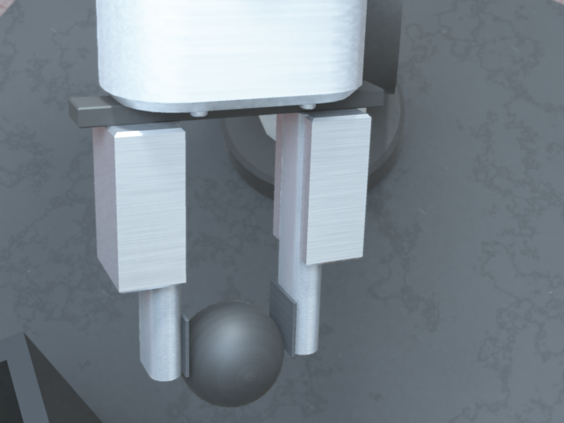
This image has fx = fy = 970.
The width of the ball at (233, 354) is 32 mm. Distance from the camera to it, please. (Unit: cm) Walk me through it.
Real size ~ 3.2 cm, as given
Edge pixels: (189, 347), (283, 361)
Apparent size = sqrt((283 - 189)**2 + (361 - 347)**2) = 95 px
Distance = focal length * real size / apparent size = 970 * 3.2 / 95 = 32.7 cm
